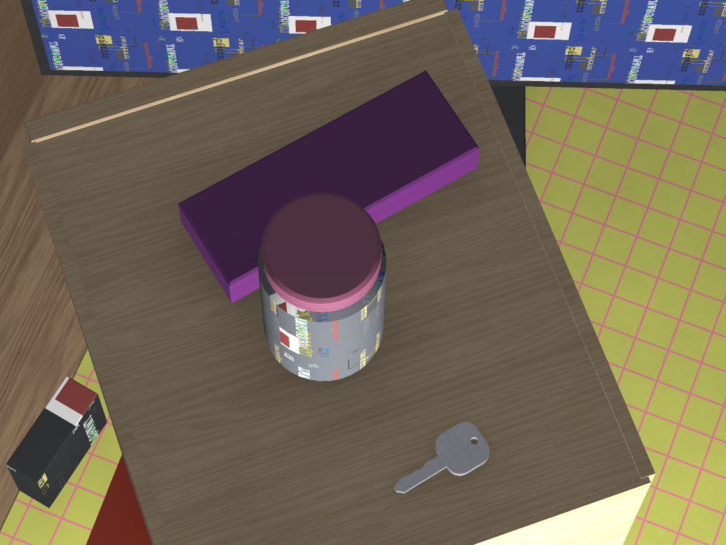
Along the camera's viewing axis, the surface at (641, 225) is 1.812 m out.
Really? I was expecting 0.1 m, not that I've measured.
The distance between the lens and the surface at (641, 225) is 1.812 m.
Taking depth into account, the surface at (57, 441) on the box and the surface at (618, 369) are 0.46 m apart.
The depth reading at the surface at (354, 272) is 1.025 m.
